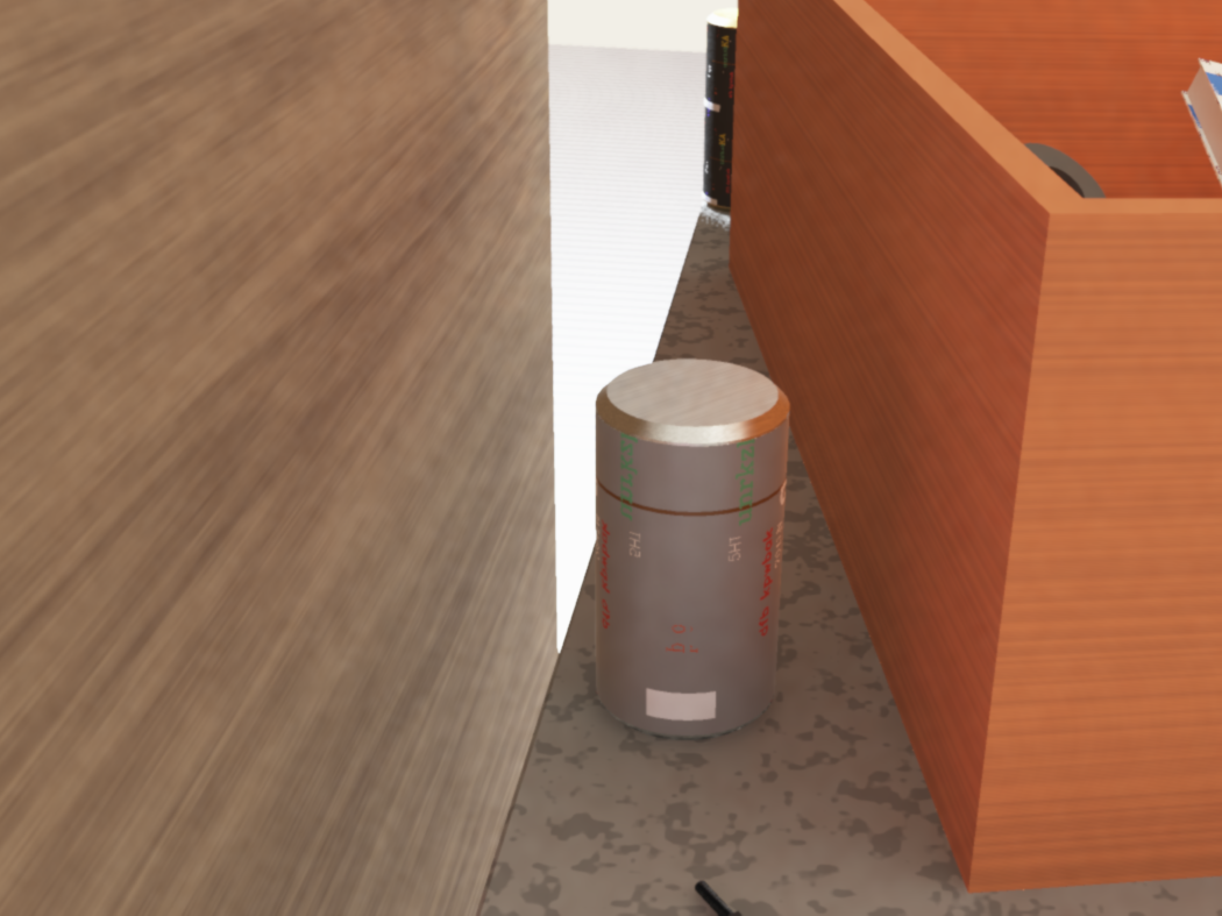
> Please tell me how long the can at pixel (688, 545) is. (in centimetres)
13.3 cm
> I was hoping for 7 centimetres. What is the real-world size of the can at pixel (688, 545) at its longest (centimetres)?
13.3 cm
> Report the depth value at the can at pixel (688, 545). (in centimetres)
53.6 cm
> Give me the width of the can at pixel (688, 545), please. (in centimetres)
6.4 cm
